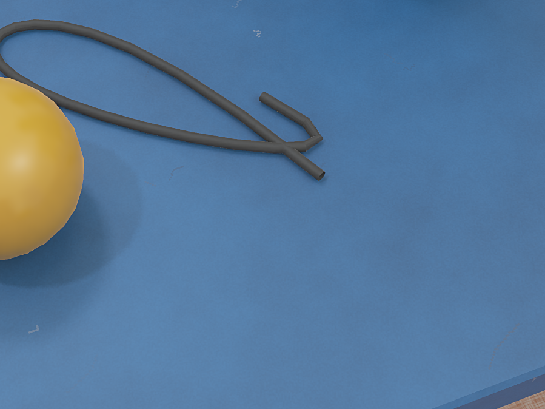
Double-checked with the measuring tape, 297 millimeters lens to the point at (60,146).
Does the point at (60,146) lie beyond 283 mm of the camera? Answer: Yes.
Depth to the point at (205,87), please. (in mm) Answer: 369 mm.
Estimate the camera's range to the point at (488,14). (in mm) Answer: 401 mm.
